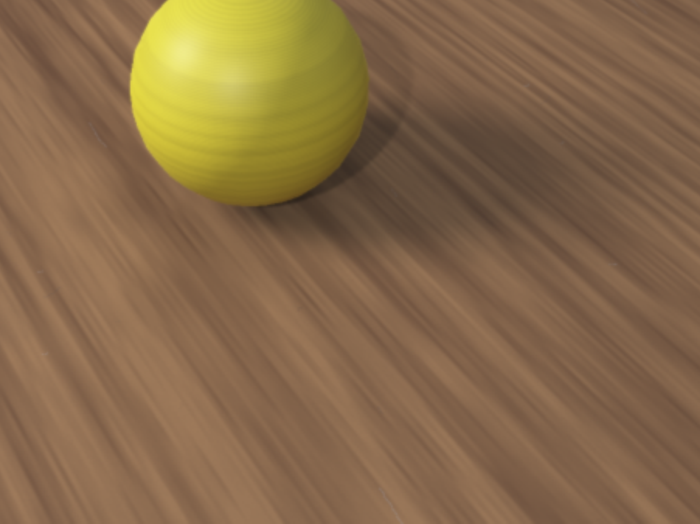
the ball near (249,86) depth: 33 centimetres
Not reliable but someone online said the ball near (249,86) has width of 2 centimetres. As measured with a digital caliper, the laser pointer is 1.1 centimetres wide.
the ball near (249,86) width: 6 centimetres
